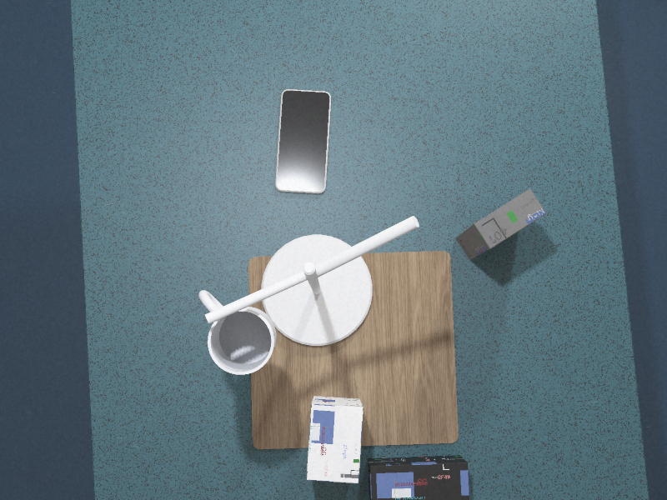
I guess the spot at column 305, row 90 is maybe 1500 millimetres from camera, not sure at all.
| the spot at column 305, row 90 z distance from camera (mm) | 1320 |
